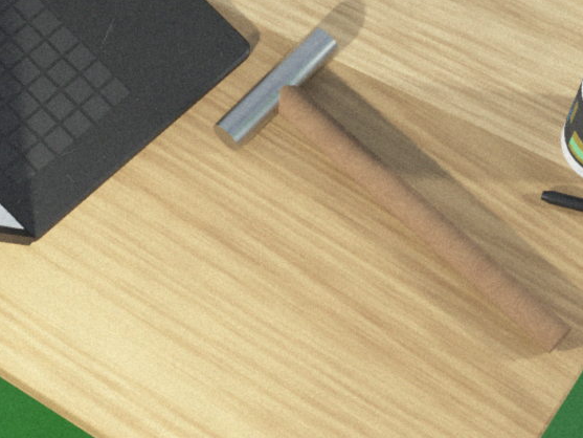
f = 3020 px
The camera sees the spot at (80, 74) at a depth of 2.24 m.
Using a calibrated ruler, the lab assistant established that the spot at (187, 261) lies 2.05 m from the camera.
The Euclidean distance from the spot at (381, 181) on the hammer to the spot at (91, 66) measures 0.22 m.
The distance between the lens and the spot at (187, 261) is 2.05 m.
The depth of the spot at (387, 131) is 2.09 m.
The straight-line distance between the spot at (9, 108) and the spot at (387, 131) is 0.26 m.
